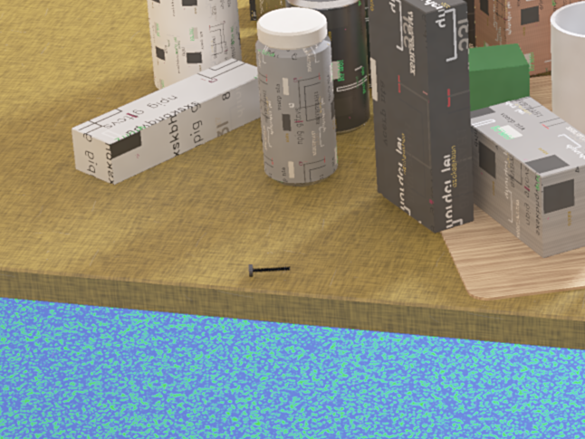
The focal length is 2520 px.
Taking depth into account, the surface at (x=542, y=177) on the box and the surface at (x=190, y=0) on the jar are 1.4 ft apart.
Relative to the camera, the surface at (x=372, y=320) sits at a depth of 6.2 ft.
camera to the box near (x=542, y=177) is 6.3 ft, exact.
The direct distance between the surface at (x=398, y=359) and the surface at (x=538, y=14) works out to 3 ft.
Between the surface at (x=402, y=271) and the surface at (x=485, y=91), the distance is 1 ft.
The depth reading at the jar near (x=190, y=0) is 7.3 ft.
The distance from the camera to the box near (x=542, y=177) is 6.3 ft.
